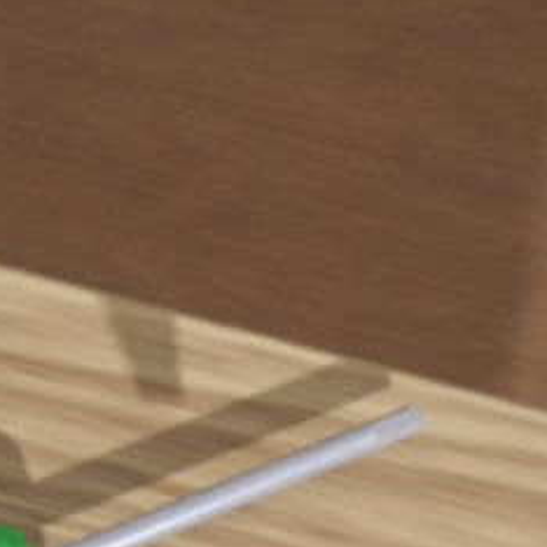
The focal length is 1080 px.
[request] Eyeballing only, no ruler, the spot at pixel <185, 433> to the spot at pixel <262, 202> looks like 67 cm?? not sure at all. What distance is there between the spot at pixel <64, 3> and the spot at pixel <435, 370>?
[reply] 61.5 cm
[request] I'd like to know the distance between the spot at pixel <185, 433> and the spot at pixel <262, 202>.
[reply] 97.3 cm
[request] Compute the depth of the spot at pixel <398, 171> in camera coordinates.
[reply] 121.9 cm
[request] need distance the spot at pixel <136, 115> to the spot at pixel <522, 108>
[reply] 43.9 cm
